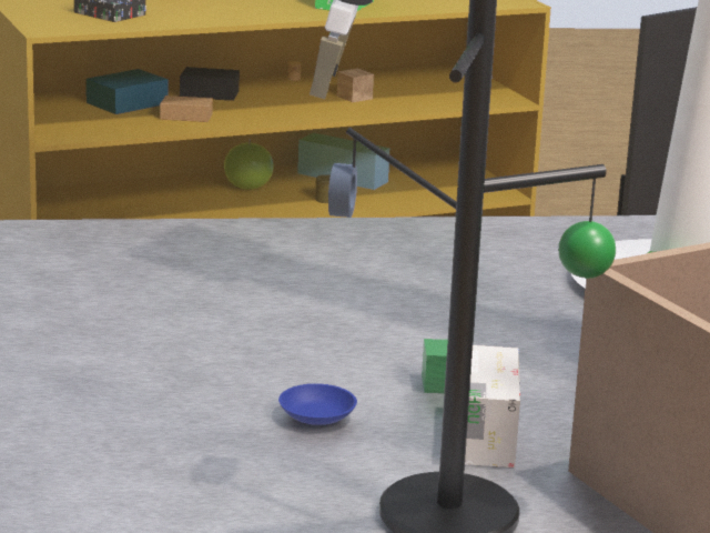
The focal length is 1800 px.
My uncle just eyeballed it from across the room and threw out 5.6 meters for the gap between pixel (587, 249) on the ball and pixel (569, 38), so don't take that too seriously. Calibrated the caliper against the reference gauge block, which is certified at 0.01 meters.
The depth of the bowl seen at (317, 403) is 1.9 meters.
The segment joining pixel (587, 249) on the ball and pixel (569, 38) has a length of 4.74 meters.
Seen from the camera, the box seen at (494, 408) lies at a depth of 1.77 meters.
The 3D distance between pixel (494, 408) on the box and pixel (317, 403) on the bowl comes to 0.22 meters.
